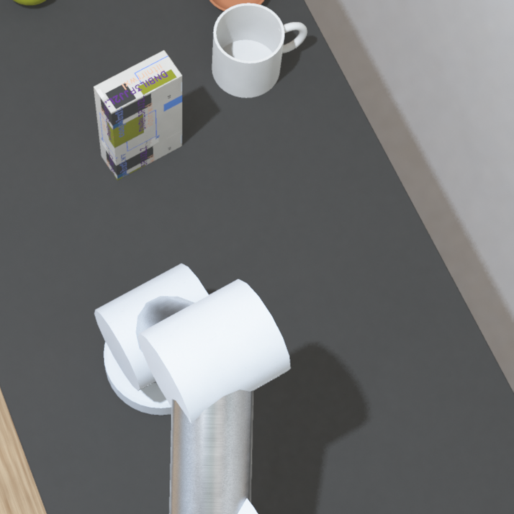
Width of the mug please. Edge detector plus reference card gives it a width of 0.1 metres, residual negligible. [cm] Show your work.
Physical span ≈ 10.0 cm (from the question)
There's nothing to calculate: the width is 10.0 cm.
